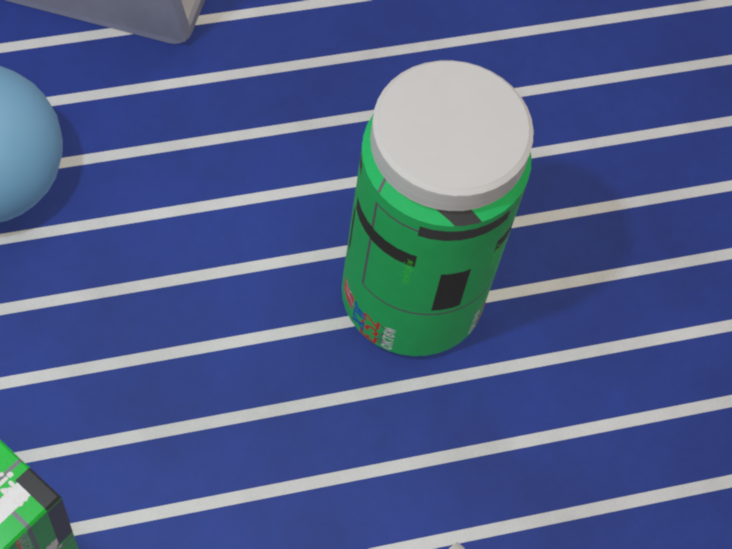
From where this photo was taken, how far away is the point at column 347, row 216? 26.7 inches
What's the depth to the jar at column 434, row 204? 20.9 inches
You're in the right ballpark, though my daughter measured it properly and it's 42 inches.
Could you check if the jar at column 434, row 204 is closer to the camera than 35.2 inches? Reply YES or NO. NO
